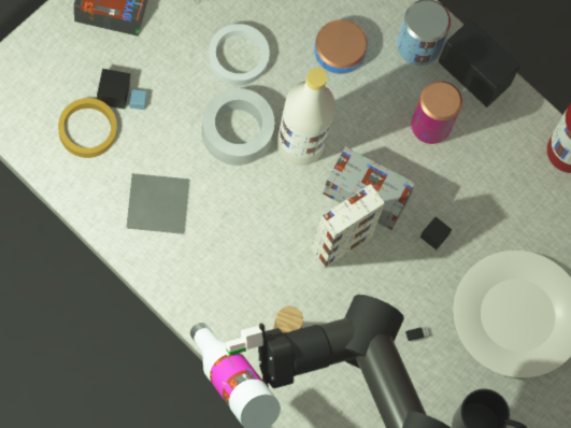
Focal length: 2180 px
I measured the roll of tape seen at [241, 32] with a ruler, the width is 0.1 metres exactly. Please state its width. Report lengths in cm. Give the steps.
Actual size: about 10.0 cm (your figure)
Answer: 10.0 cm
